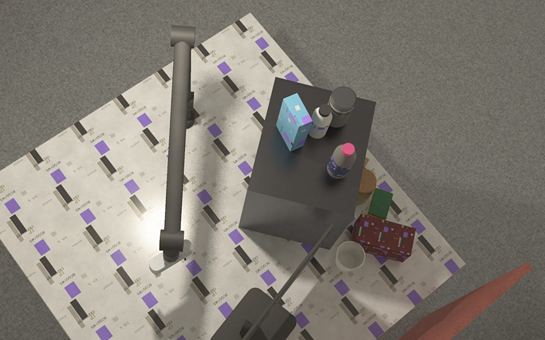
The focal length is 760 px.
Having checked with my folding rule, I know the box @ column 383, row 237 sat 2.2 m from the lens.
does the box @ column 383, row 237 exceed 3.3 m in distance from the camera nope
